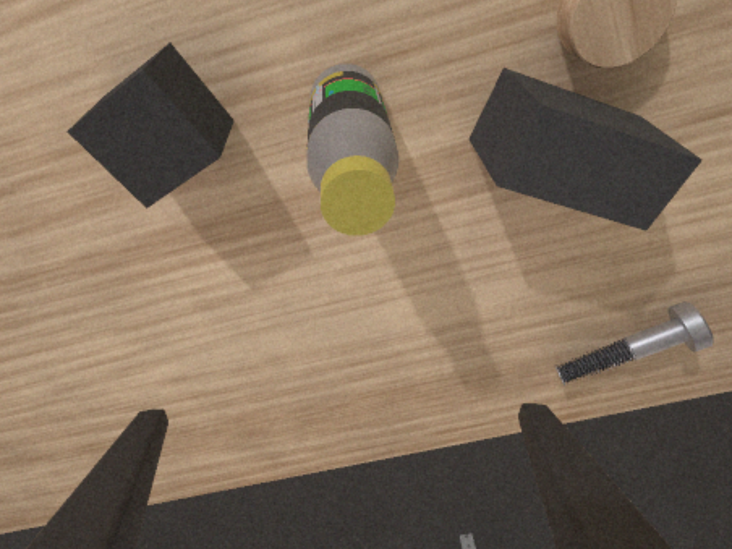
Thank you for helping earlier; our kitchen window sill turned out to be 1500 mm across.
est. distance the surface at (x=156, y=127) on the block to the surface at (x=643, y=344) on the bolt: 383 mm
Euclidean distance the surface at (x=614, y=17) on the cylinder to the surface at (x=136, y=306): 362 mm
